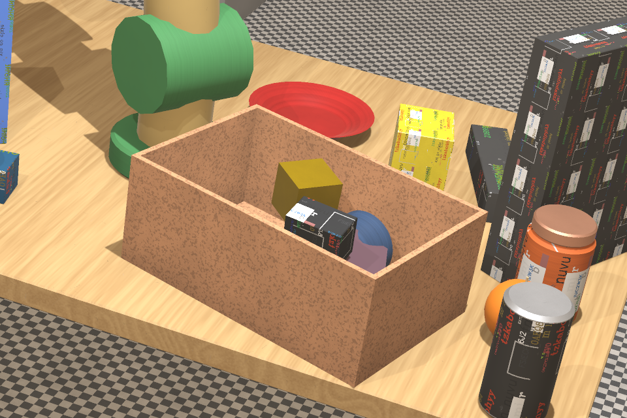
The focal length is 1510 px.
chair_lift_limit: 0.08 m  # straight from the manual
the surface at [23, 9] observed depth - 2.1 m
